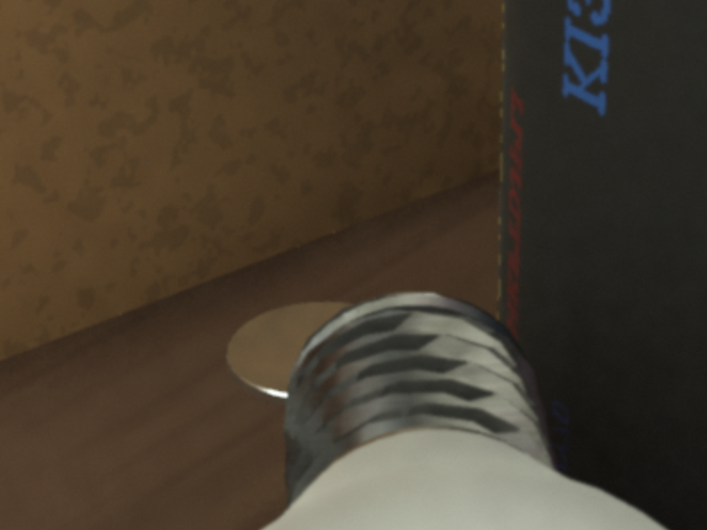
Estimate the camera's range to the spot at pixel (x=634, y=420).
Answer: 18.2 cm
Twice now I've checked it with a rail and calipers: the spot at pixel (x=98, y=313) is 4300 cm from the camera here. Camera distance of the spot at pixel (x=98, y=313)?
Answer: It looks closer to 24.8 cm, so I'd double-check that 4300 cm.
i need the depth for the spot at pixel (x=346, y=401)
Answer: 16.6 cm
